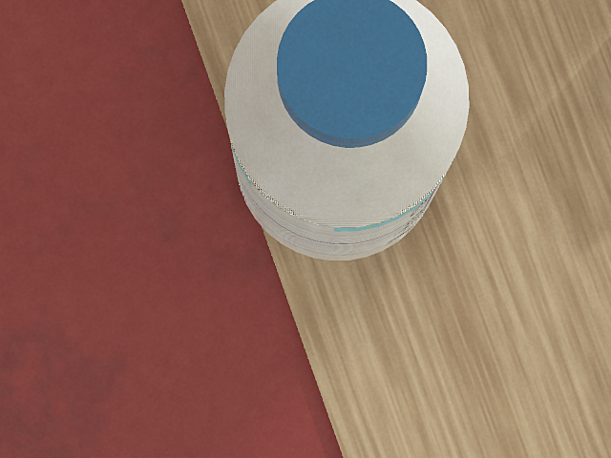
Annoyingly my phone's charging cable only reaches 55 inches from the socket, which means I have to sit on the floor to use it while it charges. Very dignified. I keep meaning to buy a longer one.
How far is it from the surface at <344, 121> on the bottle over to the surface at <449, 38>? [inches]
2.1 inches
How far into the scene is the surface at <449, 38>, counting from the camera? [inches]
19.1 inches
